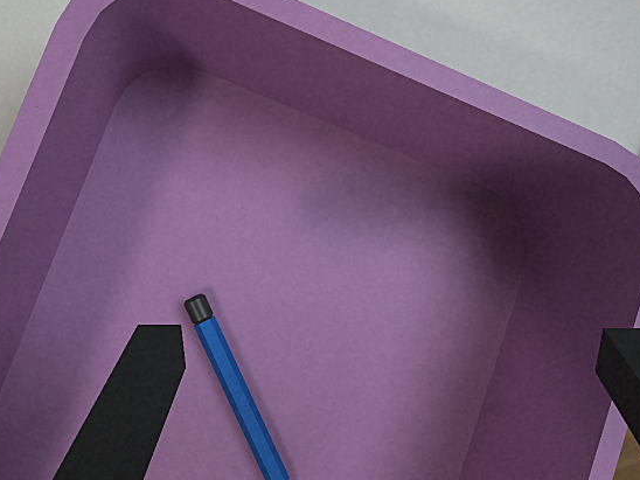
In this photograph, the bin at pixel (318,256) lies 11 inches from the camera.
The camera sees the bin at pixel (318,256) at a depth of 11 inches.
